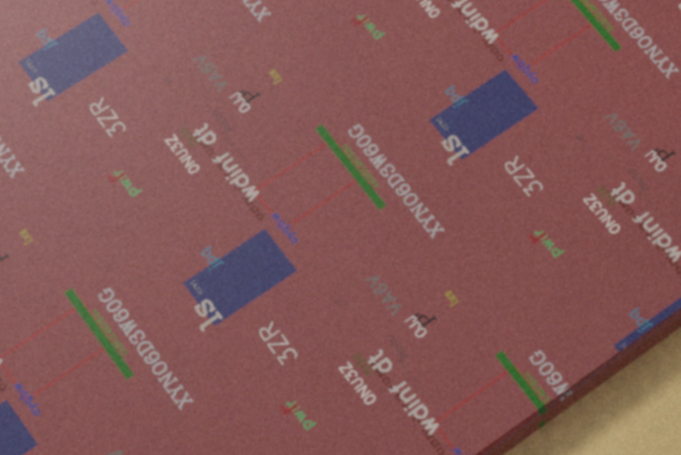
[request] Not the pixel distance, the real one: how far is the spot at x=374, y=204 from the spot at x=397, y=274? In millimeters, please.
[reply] 15 millimetres.
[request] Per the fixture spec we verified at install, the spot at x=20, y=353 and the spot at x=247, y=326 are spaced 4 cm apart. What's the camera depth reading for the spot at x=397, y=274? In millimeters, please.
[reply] 371 millimetres.
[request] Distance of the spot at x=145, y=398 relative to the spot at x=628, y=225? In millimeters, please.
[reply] 92 millimetres.
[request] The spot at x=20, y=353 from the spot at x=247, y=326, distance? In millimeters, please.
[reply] 40 millimetres.
